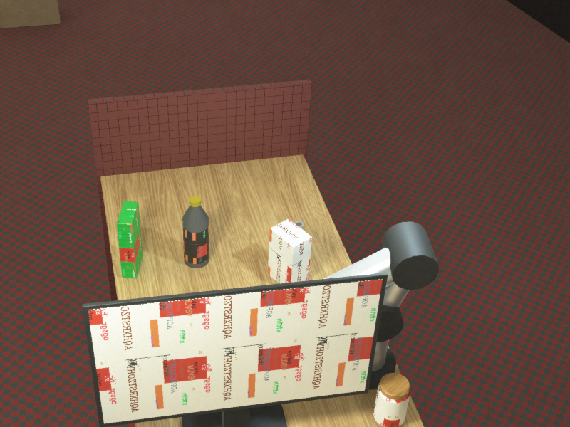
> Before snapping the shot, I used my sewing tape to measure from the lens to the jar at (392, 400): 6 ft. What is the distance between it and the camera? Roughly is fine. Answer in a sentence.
You said it's 6 ft.
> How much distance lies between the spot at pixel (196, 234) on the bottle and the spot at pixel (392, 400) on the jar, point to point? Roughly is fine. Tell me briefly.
2 ft
